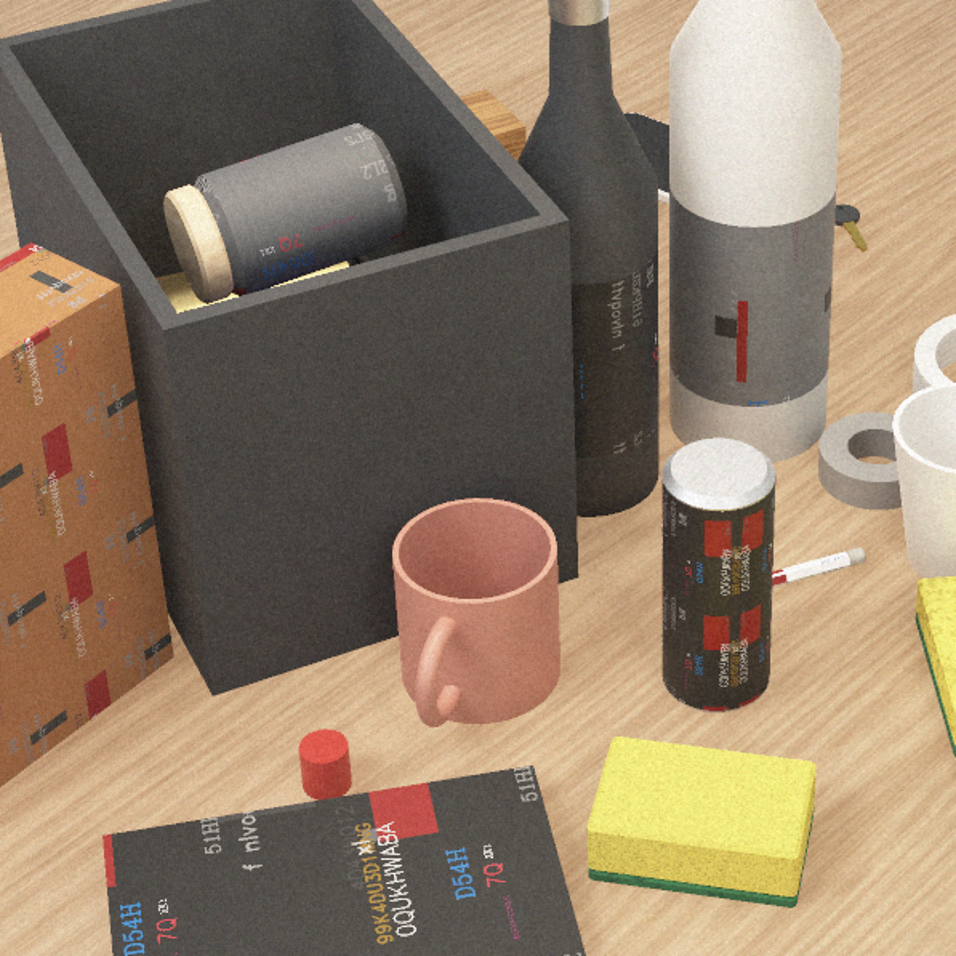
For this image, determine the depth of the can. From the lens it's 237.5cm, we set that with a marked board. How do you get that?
Distance from the camera ~ 237.5 cm (from the question)
There's nothing to calculate: the depth is 237.5 cm.
